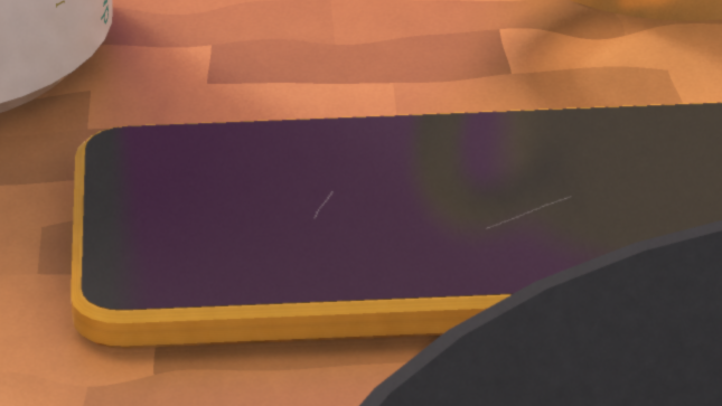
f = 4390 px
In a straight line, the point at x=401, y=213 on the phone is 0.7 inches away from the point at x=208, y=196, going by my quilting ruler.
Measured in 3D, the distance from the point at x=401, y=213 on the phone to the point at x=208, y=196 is 0.7 inches.
